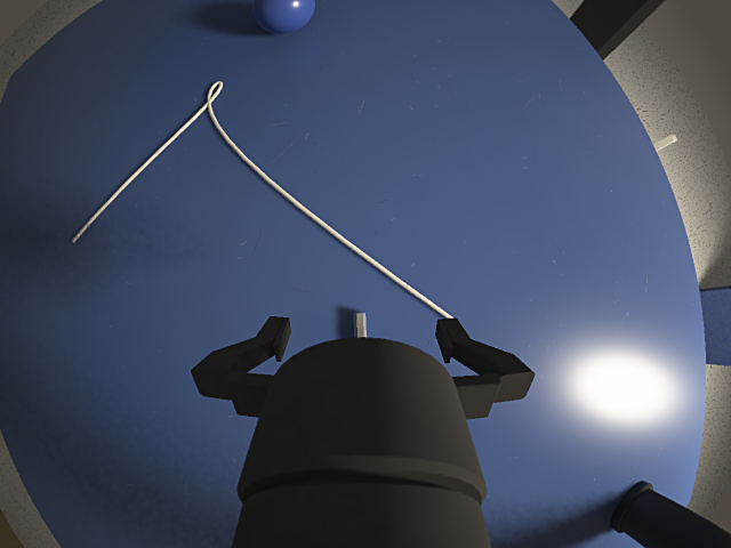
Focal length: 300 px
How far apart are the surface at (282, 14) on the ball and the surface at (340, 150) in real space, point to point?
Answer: 17 centimeters
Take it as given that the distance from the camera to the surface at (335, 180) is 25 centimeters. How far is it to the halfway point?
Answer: 12.5 centimeters
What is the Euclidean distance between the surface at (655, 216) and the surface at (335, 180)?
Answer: 44.4 centimeters
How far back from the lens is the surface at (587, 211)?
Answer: 27.2 centimeters
